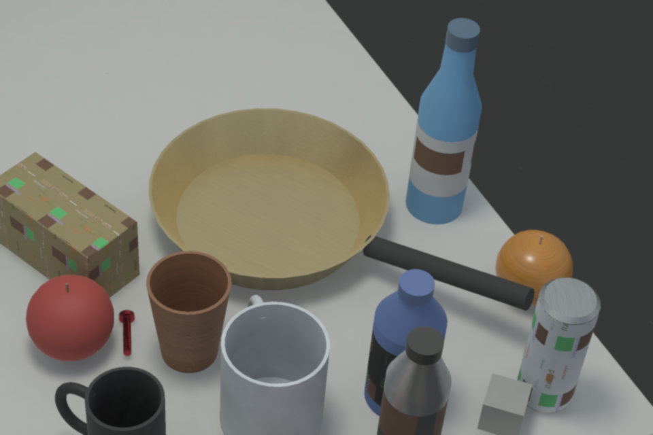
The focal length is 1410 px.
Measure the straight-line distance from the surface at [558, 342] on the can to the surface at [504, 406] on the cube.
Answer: 7.9 cm.
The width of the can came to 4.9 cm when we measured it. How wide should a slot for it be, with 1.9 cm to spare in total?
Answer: 6.8 cm.
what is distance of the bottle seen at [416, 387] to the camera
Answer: 108.8 cm.
